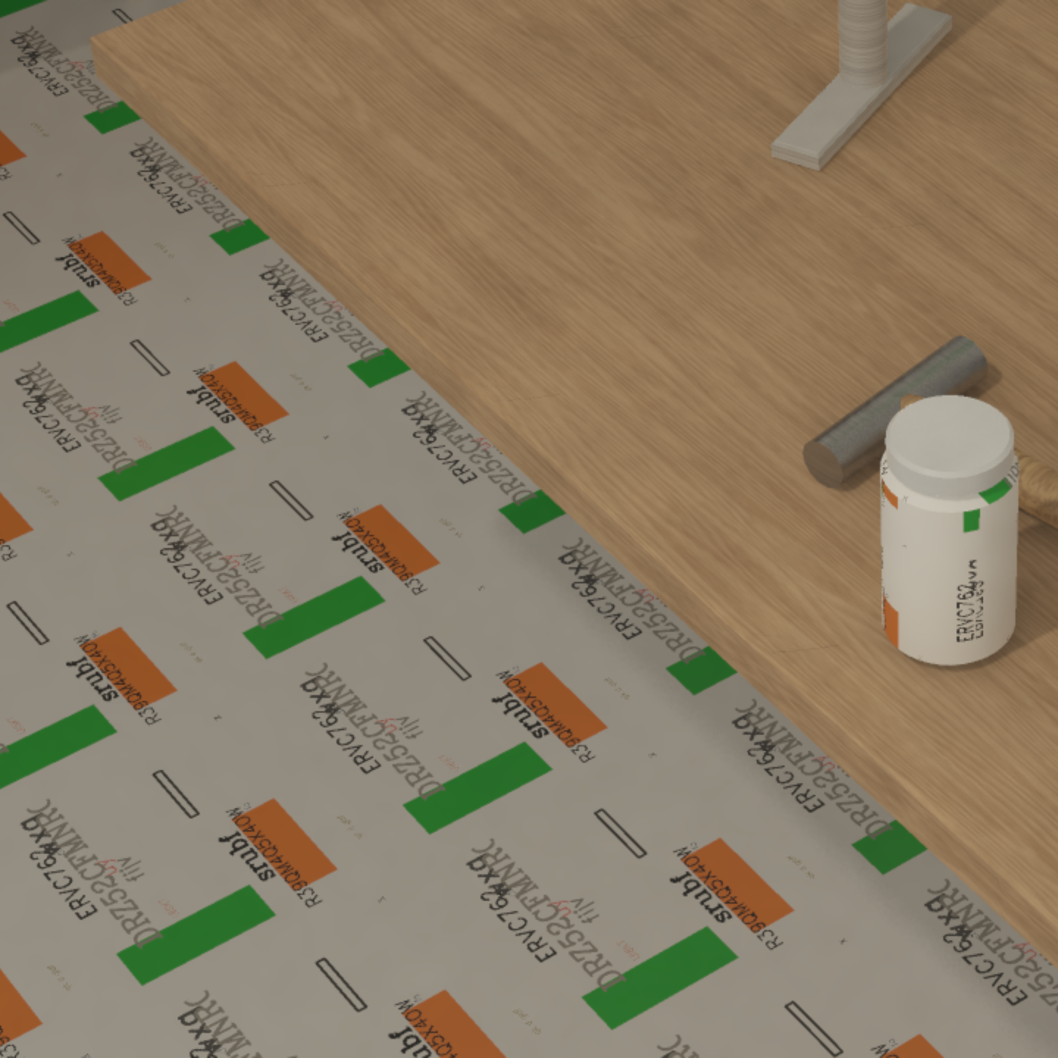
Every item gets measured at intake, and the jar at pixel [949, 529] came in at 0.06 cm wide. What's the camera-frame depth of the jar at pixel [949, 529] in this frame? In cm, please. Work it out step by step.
0.06 cm can't be right, so I'll go by the picture.
Actual span ≈ 6.0 cm
Edges: (882, 530), (1016, 530)
Apparent span = 1016 - 882 = 134 px
Focal length ≈ 3480 px
Distance from the camera = focal length * actual span / apparent span = 3480 * 6.0 / 134 = 155.8 cm
